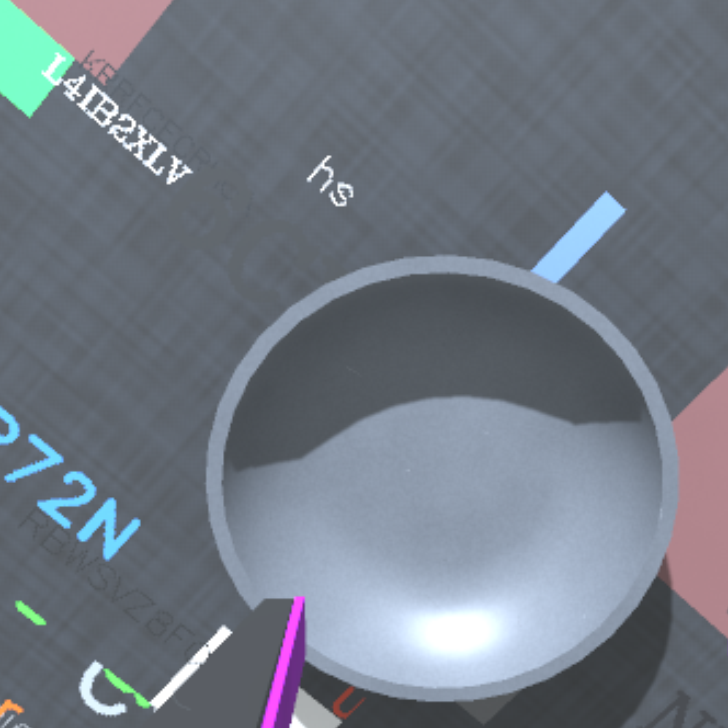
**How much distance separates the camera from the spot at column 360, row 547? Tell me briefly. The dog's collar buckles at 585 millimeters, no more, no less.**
208 millimeters or so.

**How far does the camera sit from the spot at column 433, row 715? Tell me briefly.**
Close to 220 millimeters.

